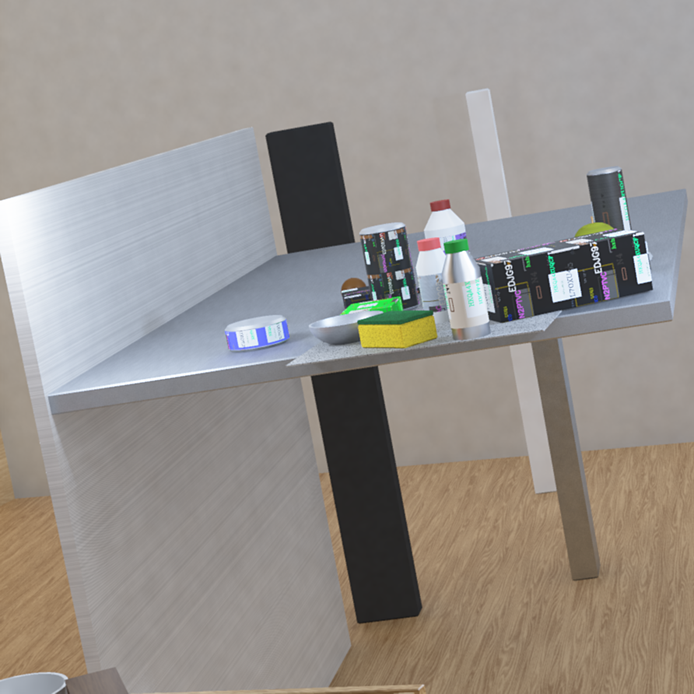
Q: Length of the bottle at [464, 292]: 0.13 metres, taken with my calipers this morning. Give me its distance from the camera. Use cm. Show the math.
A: Physical size = 13.0 cm (your figure)
Endpoints: (455, 239), (472, 338)
Apparent size = sqrt((472 - 455)**2 + (338 - 239)**2) = 100 px
Focal length ~ 1960 px
Depth = focal length * physical size / apparent size = 1960 * 13.0 / 100 = 254.8 cm
